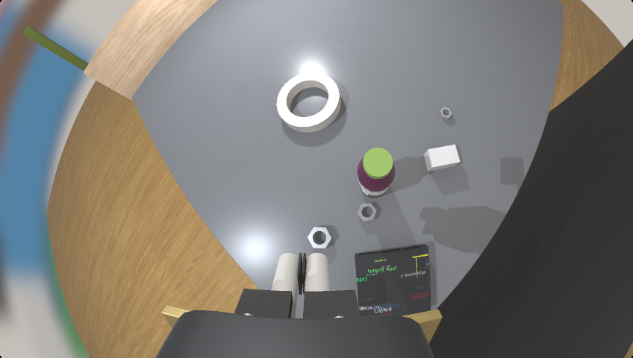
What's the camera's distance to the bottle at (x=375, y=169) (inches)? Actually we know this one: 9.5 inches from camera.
9.5
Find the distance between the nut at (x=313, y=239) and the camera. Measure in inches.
14.8
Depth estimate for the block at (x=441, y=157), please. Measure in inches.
13.2
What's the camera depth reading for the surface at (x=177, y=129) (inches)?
20.4
